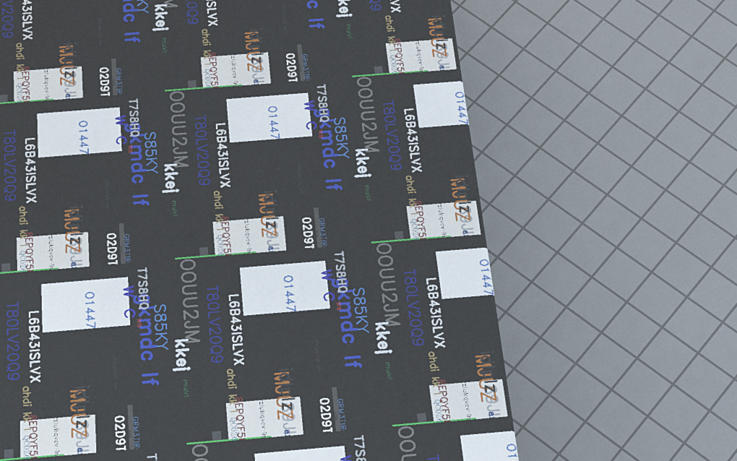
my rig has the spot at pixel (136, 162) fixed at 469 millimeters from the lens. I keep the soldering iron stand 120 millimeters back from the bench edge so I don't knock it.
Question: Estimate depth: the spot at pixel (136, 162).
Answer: 469 millimeters

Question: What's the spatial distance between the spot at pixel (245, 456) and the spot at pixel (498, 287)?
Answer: roughly 113 millimeters

